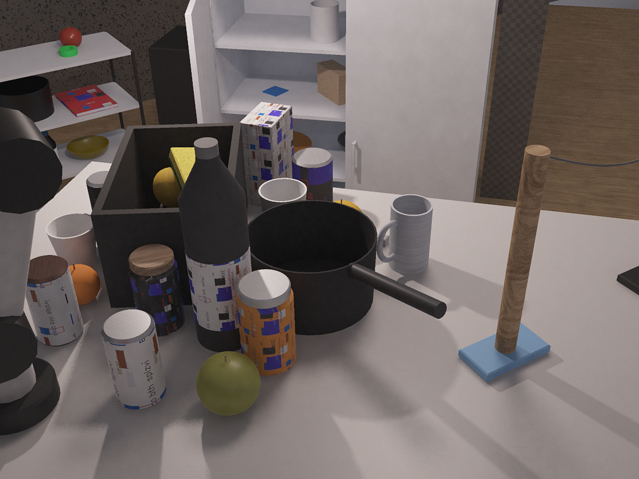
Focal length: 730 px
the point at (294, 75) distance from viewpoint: 240.5 cm
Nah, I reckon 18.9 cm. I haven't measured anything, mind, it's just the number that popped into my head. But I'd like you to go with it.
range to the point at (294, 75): 240.5 cm
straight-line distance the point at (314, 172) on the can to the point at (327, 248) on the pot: 15.5 cm
